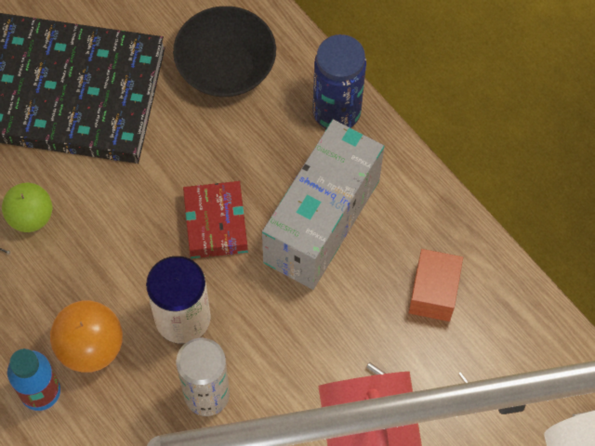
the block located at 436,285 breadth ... 0.05 m.
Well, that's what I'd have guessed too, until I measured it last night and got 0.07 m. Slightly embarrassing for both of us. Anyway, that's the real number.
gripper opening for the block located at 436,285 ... 0.07 m.
